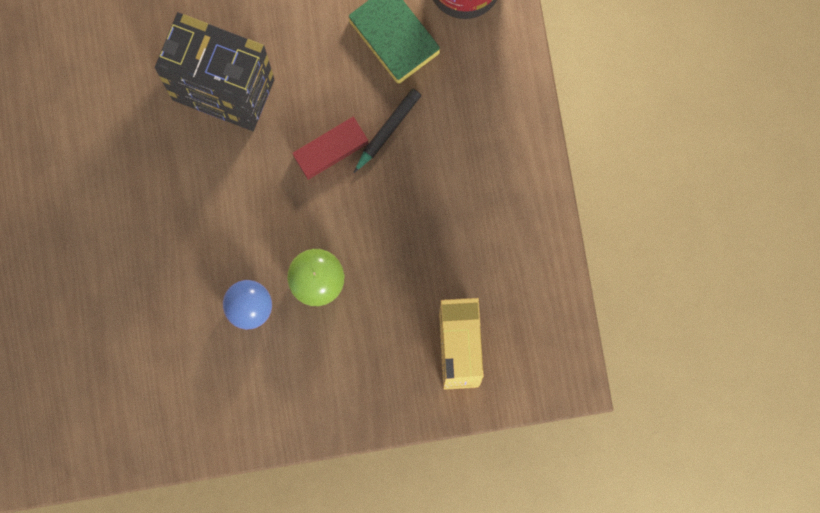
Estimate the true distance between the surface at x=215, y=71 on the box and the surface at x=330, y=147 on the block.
0.7 feet.
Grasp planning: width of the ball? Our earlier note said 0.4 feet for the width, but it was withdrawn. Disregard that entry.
0.2 feet.
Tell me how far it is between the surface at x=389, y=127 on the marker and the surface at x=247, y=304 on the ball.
0.9 feet.
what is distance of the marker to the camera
8.5 feet.
